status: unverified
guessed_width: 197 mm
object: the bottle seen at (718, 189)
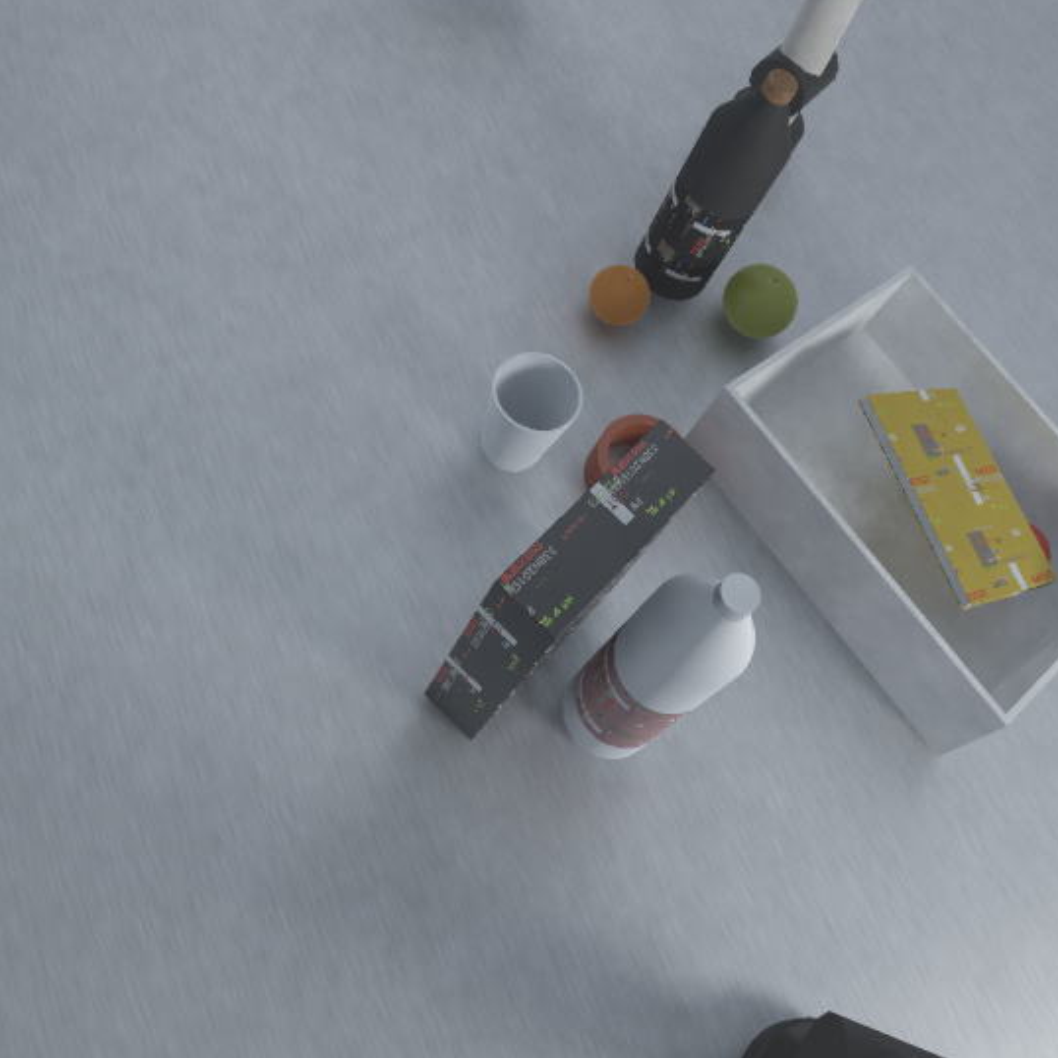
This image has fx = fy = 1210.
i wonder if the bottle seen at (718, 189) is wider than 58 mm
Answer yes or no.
Yes
